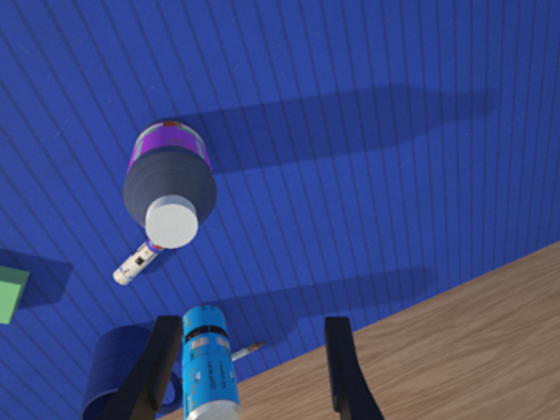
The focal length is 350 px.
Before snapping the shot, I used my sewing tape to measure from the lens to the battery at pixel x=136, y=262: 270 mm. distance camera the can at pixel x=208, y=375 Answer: 256 mm
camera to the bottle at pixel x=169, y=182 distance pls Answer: 165 mm
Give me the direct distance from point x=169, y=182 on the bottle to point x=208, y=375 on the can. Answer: 160 mm
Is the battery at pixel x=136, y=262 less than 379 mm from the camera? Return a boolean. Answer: true
